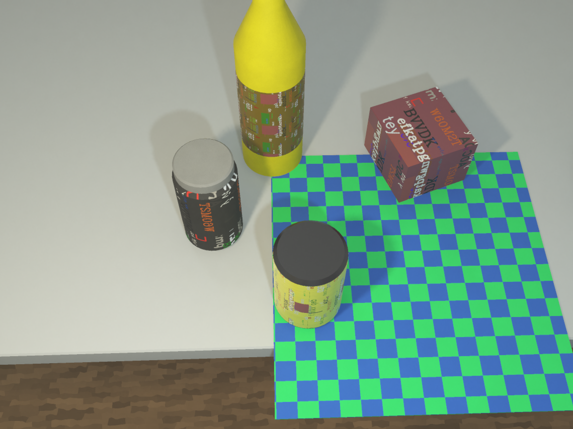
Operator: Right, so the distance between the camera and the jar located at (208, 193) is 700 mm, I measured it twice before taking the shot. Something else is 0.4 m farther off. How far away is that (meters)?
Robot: 1.1 m
